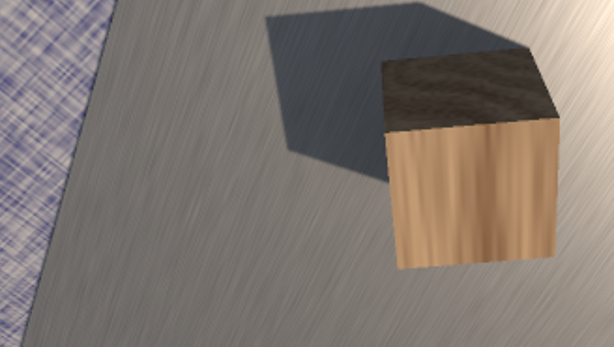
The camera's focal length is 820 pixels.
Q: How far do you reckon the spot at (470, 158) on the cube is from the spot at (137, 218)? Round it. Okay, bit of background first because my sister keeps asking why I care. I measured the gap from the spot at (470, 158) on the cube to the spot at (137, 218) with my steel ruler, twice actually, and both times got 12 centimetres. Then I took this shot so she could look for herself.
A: 12 centimetres.
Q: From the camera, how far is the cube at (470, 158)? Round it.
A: 20 centimetres.
